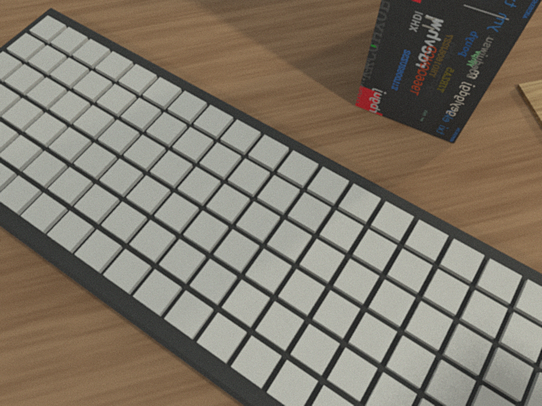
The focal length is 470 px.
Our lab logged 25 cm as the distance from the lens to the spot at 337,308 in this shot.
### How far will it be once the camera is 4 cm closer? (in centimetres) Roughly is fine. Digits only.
21

